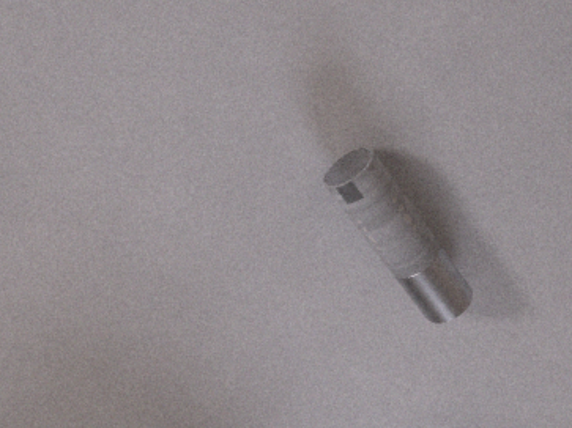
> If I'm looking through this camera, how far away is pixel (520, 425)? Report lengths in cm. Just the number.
23.1
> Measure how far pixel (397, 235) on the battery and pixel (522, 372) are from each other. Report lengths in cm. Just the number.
7.2
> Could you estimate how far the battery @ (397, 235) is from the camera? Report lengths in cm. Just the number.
18
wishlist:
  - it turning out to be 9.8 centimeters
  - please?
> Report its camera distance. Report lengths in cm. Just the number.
18
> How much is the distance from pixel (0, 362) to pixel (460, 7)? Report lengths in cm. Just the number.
15.6
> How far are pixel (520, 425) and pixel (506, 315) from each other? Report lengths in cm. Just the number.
4.3
